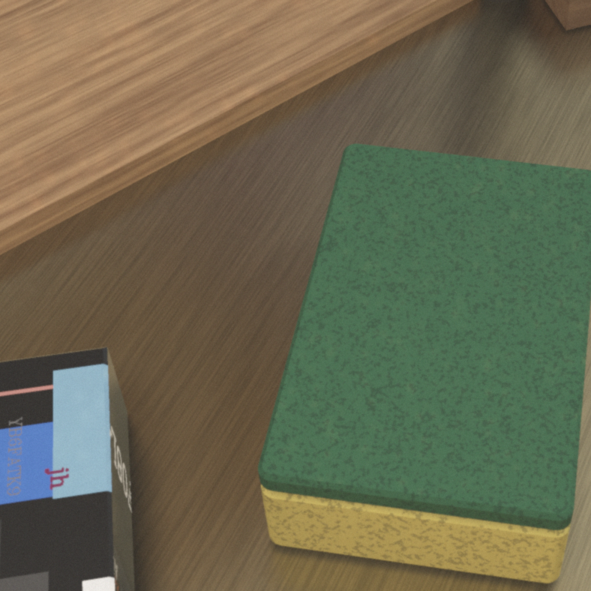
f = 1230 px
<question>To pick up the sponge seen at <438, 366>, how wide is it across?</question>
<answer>6.4 cm</answer>
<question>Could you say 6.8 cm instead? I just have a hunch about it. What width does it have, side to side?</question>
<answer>6.4 cm</answer>
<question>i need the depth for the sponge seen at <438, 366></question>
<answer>27 cm</answer>
